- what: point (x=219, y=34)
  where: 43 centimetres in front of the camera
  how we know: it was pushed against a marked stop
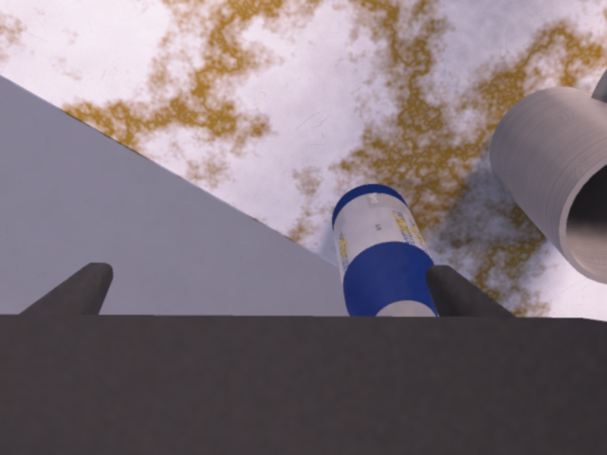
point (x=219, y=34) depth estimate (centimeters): 43
